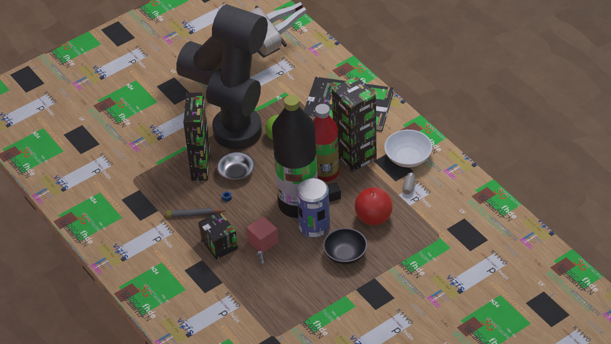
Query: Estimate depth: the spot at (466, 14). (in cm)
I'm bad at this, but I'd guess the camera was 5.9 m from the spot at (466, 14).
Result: It's roughly 481 centimetres from the lens.
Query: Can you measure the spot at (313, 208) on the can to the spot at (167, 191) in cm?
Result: Looks like 37 centimetres.
